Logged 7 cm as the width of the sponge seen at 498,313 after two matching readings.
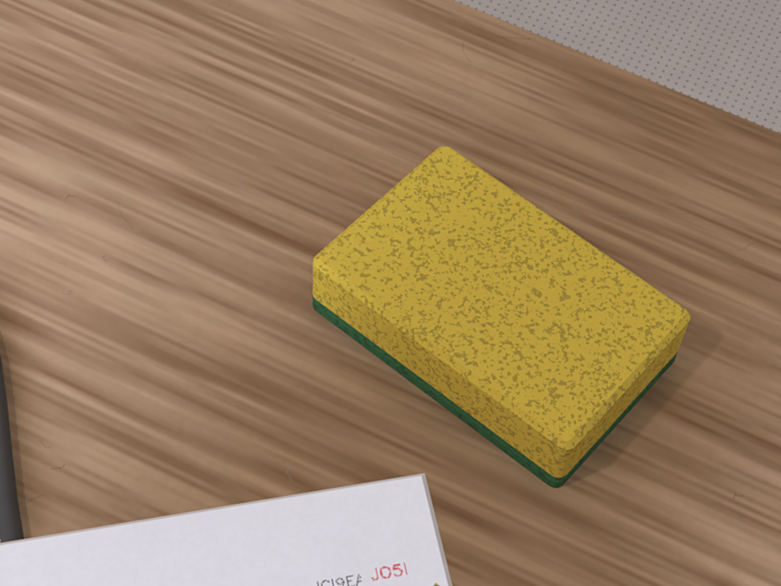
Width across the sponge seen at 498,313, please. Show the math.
True size = 7.0 cm (as stated)
So the width is 7.0 cm.
